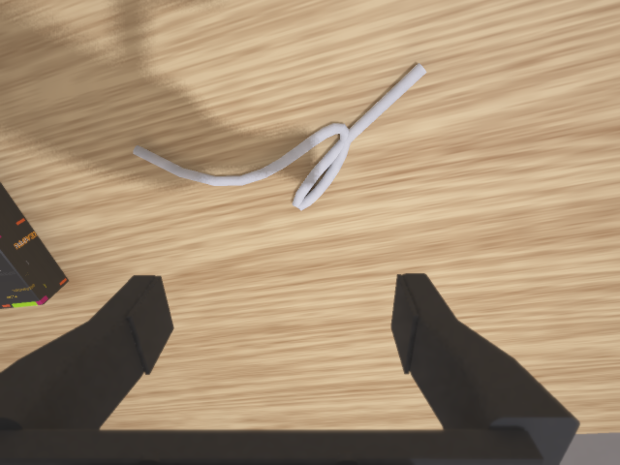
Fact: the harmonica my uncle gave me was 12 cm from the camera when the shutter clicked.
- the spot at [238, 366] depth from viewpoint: 33 cm
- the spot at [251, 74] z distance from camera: 19.3 cm
